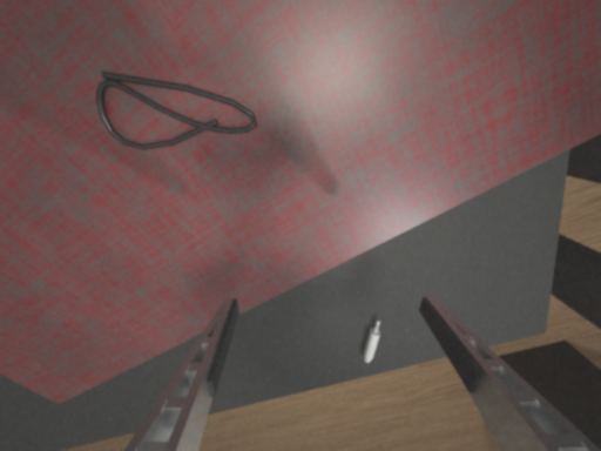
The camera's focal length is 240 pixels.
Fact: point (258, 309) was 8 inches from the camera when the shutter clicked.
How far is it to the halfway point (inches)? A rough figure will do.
4 inches
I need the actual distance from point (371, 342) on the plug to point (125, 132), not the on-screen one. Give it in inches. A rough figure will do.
roughly 10 inches
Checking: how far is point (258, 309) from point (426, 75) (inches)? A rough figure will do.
roughly 8 inches
